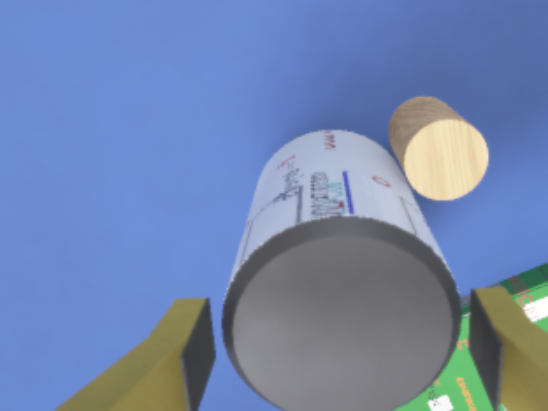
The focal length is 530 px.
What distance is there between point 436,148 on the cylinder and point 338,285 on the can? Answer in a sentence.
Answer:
The Euclidean distance from point 436,148 on the cylinder to point 338,285 on the can measures 7.7cm.
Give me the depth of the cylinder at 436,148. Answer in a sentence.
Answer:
The cylinder at 436,148 is at a depth of 19.8cm.
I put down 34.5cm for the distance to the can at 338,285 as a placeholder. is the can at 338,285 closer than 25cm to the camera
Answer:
yes
